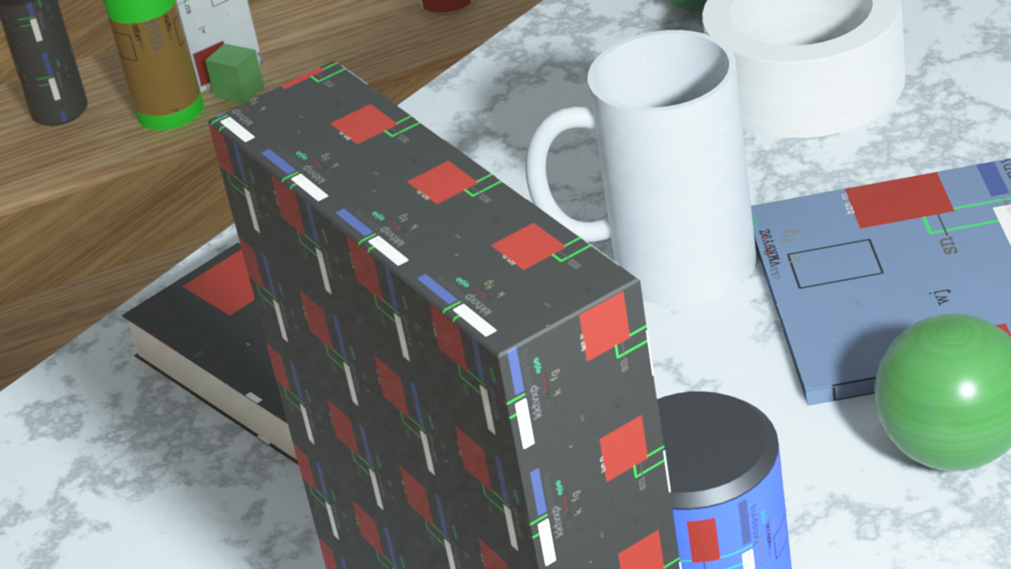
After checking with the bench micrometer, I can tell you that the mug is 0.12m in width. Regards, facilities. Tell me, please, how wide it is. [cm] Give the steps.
Actual size: about 12.0 cm (your figure)
Answer: 12.0 cm
